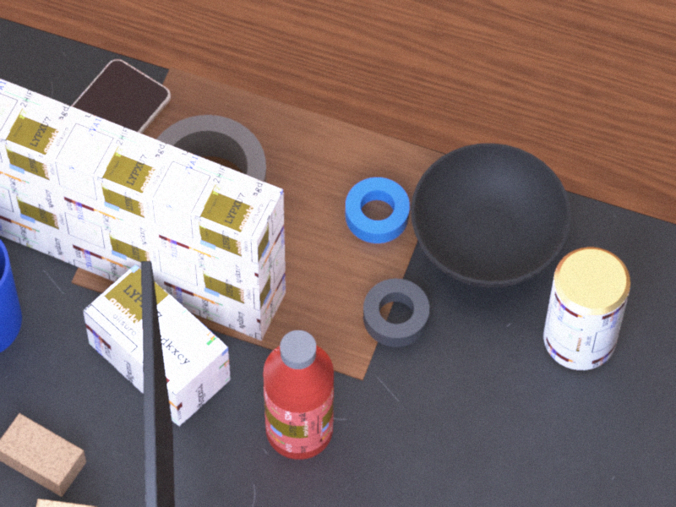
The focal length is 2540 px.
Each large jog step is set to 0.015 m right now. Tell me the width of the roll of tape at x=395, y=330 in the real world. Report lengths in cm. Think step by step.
Depth ~ 229.7 cm
Endpoints: (363, 313), (428, 313)
Span in pixels = 428 - 363 = 65 px
Actual span = depth * span in pixels / focal length = 229.7 * 65 / 2540 = 5.9 cm
